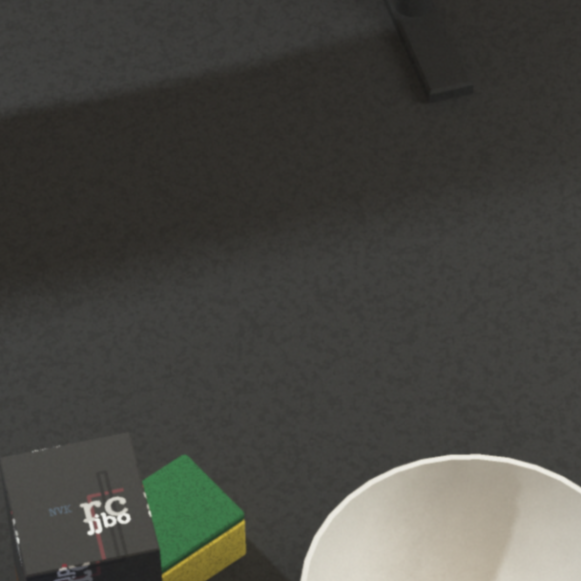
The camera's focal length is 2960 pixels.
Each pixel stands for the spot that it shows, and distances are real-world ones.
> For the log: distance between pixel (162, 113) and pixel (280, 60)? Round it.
Going straight from pixel (162, 113) to pixel (280, 60) covers 0.1 m.
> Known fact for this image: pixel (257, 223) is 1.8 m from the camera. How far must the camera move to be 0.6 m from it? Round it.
Going by the figure you gave, it's 1.2 m.
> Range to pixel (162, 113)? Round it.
Pixel (162, 113) is at a depth of 1.9 m.
